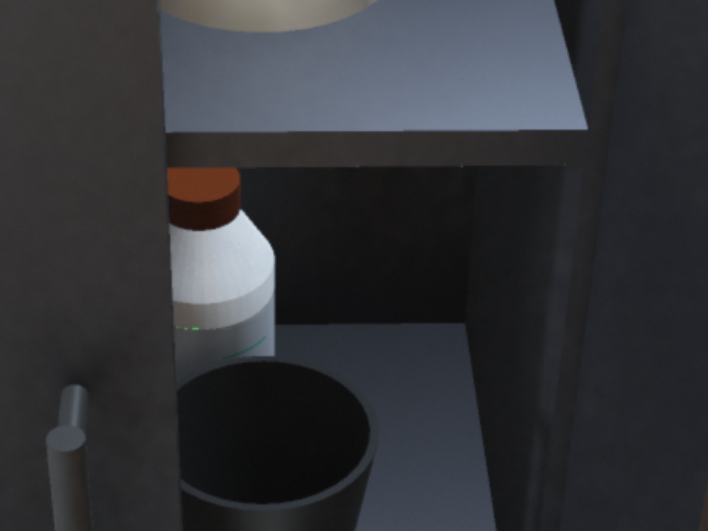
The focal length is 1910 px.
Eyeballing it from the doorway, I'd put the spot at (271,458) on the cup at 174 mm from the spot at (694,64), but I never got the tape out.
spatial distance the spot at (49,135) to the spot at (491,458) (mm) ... 298
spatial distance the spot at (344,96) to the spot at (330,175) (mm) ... 246
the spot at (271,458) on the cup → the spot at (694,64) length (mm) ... 312
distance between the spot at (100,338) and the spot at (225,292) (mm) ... 164
